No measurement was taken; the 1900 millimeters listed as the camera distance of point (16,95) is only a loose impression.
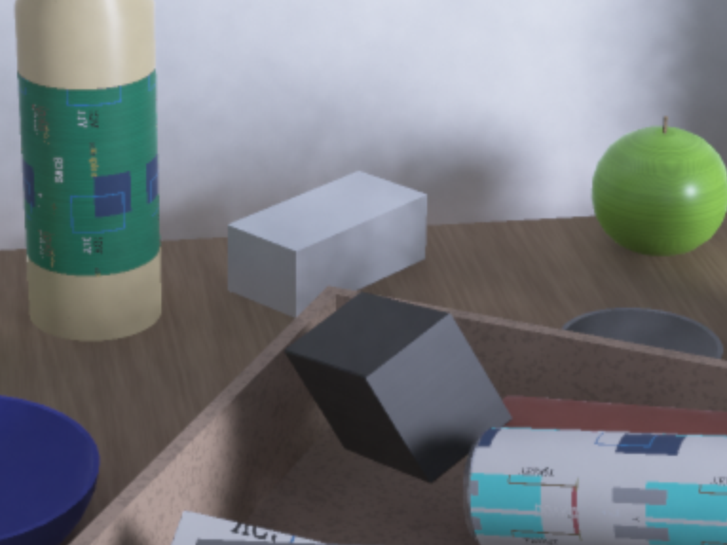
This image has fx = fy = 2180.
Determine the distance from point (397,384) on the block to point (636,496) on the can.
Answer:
Roughly 119 millimeters.
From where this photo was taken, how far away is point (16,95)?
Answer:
Roughly 1384 millimeters.
